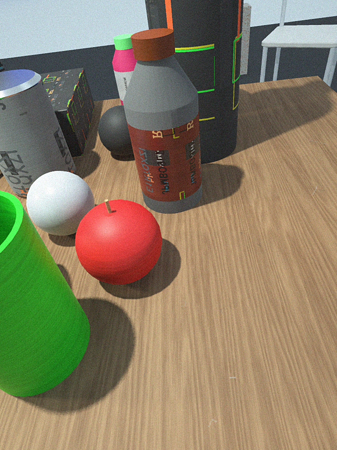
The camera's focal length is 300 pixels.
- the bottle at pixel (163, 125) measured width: 57 millimetres
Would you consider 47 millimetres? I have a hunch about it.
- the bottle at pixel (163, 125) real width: 57 millimetres
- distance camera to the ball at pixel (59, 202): 237 millimetres
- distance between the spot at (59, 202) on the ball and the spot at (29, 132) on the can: 90 millimetres
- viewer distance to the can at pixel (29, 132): 277 millimetres
